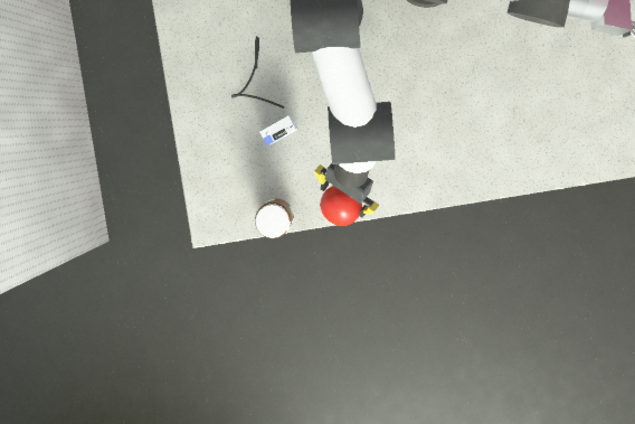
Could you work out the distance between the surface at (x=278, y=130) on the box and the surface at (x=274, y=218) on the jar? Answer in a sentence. They're about 0.18 m apart.
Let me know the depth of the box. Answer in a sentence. I'd estimate 2.92 m.
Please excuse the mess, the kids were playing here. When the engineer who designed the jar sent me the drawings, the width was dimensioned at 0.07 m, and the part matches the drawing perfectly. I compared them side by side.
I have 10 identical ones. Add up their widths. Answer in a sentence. Going by the figure you gave, it's 0.7 m.
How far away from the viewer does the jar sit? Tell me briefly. Depth: 2.62 m.
